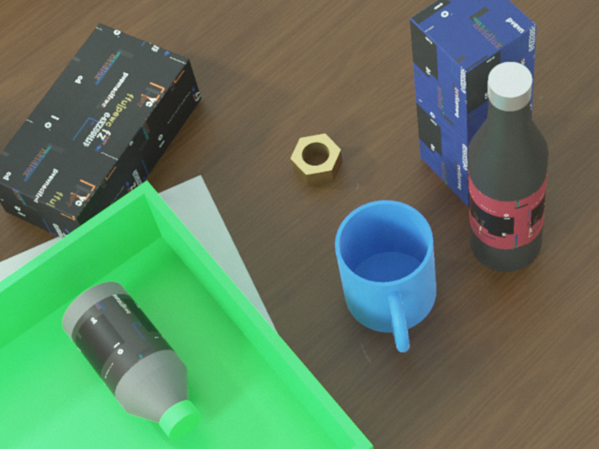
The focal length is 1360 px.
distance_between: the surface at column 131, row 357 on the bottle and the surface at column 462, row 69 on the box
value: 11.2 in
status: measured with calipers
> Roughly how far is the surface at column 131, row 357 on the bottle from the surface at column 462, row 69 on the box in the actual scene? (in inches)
11.2
